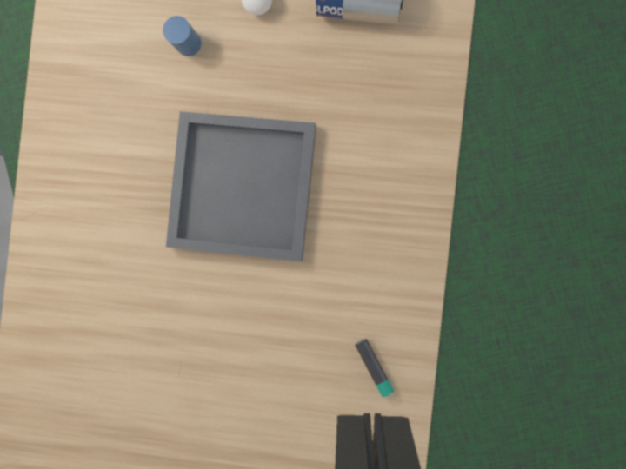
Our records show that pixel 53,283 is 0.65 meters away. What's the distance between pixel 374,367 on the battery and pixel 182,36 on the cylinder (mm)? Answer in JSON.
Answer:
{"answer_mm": 381}
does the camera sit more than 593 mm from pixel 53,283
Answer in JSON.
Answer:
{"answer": true}
